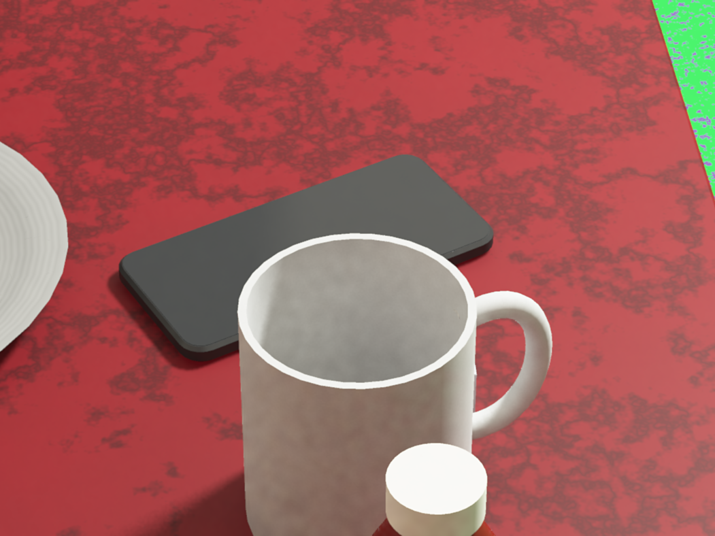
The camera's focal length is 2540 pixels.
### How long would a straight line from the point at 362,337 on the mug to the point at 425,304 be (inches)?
~1.4 inches.

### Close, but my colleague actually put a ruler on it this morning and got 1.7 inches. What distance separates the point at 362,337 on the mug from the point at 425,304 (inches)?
1.7 inches.

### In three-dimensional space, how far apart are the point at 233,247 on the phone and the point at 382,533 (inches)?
~16.1 inches.

